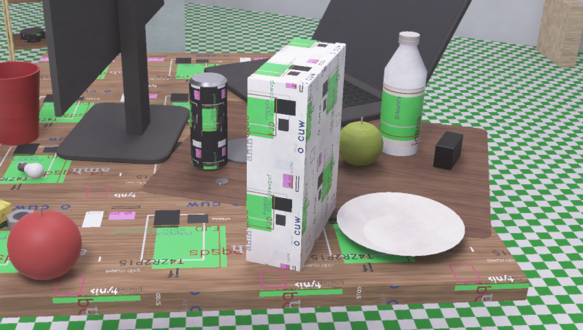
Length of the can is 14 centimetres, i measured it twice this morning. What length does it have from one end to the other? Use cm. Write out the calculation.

Actual size = 14.0 cm, as given
There's nothing to calculate: the length is 14.0 cm.
